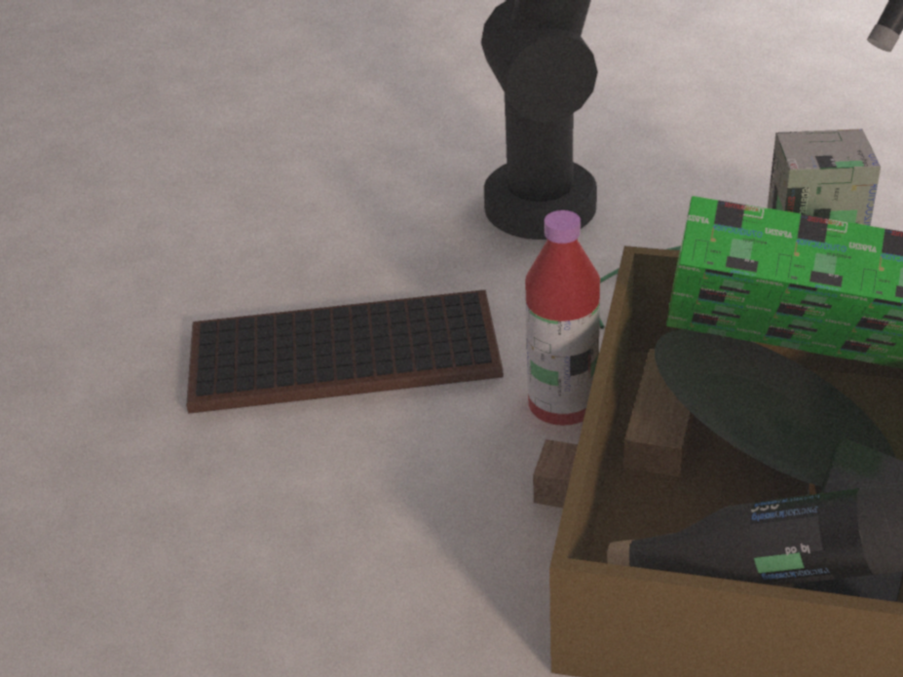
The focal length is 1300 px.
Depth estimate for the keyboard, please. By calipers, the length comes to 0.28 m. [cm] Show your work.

Physical size = 28.0 cm (as stated)
Endpoints: (189, 367), (494, 332)
Apparent size = √((494 - 189)² + (367 - 332)²) = 307 px
Distance from the camera = focal length × physical size / apparent size = 1300 × 28.0 / 307 = 118.6 cm
